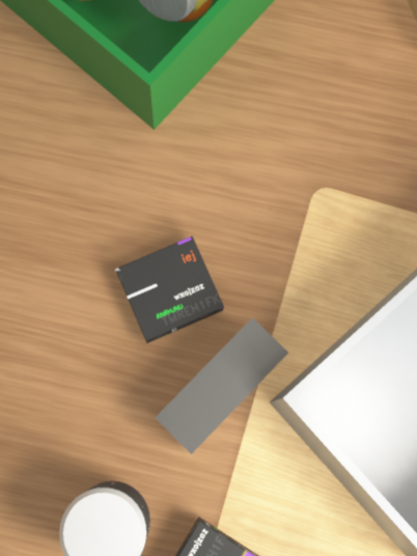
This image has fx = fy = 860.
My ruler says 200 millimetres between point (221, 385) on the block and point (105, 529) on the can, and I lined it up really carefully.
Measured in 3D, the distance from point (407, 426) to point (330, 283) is 195 millimetres.
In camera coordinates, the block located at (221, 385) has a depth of 964 millimetres.
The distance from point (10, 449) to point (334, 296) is 437 millimetres.
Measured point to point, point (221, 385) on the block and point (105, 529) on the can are 200 millimetres apart.
